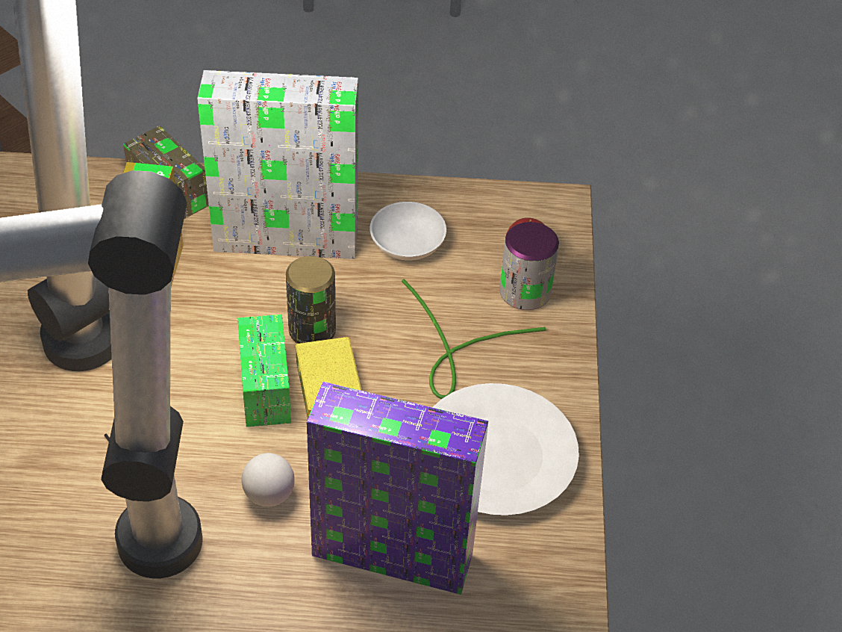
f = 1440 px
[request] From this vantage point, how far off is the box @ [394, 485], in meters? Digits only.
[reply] 1.6
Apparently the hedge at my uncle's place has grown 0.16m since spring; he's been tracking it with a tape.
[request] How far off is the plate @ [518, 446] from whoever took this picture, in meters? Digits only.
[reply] 1.87
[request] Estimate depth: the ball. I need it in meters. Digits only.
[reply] 1.77
